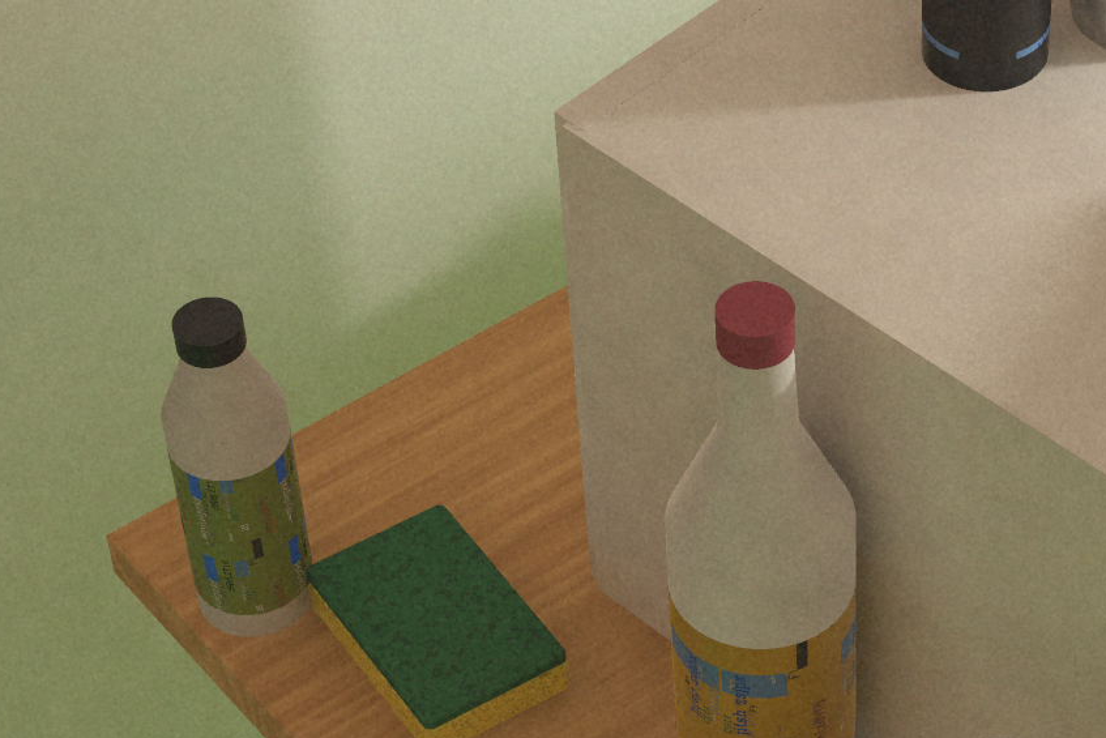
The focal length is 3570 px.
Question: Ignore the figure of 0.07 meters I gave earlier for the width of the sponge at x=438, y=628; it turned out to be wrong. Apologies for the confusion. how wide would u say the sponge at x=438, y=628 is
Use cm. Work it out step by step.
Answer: Distance from the camera ≈ 159.6 cm
Opposite edges: (371, 679), (503, 576)
Apparent size = sqrt((503 - 371)^2 + (679 - 576)^2) = 167 px
True size = distance from the camera * apparent size / focal length = 159.6 * 167 / 3570 = 7.5 cm
